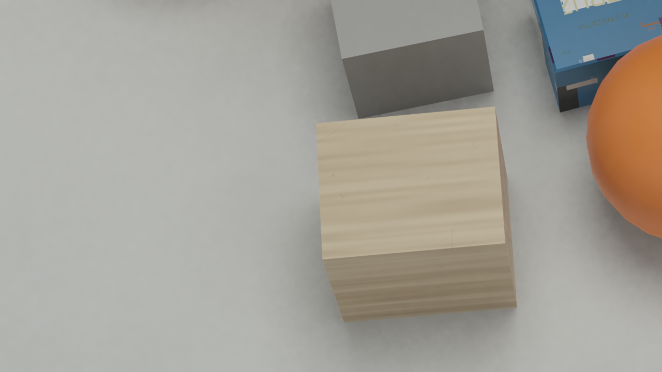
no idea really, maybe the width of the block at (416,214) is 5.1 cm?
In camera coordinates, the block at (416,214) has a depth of 91.4 cm.
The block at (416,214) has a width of 6.5 cm.
